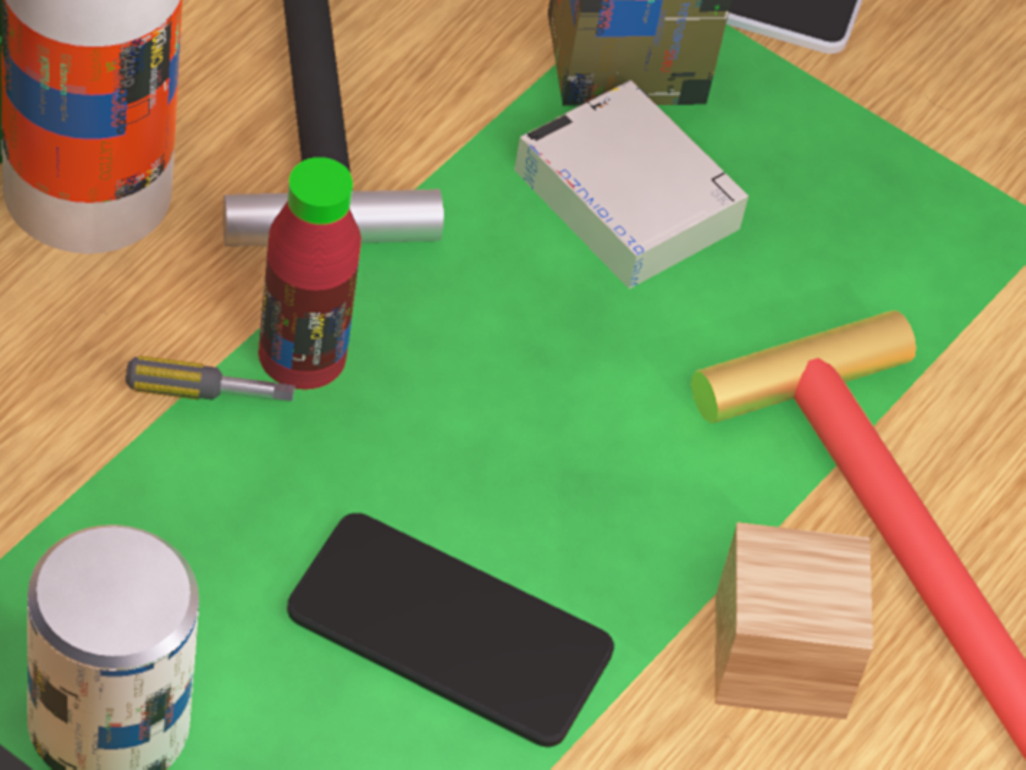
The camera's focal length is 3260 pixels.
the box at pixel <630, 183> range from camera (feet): 5
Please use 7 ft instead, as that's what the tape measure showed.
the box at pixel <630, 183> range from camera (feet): 7
